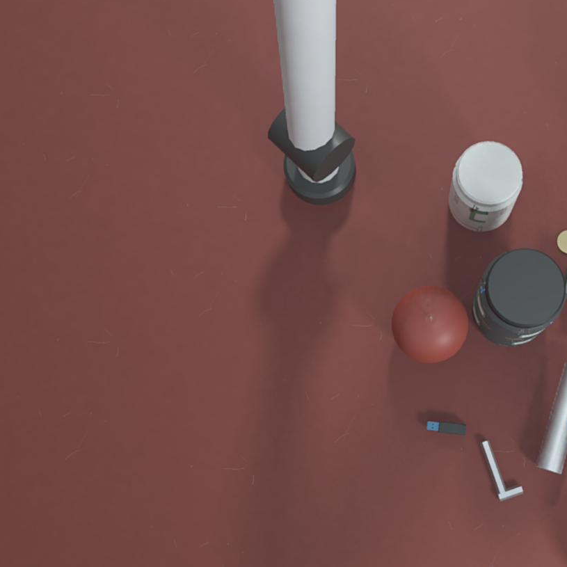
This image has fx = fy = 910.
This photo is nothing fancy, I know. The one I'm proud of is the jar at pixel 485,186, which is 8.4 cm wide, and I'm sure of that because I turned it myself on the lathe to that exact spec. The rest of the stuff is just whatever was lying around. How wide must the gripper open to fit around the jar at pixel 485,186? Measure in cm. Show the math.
Actual span = 8.4 cm (from the question)
Answer: 8.4 cm
